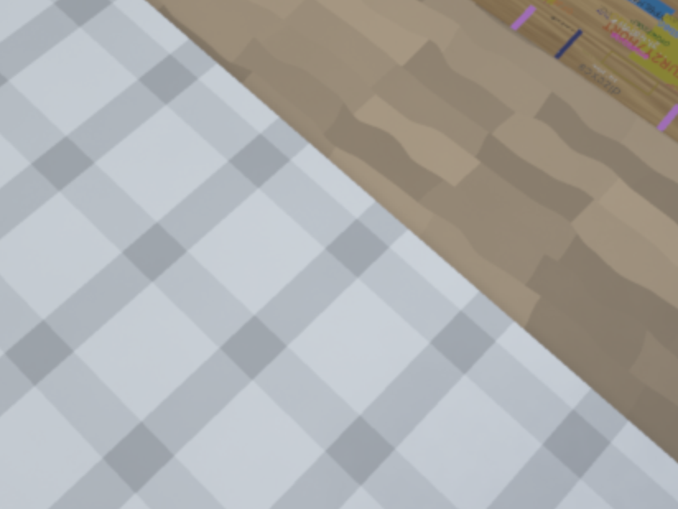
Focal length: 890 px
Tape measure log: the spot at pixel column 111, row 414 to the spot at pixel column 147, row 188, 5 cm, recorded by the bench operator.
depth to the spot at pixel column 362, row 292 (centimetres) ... 19
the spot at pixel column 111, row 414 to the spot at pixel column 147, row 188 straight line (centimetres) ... 5
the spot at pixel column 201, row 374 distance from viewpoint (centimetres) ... 18
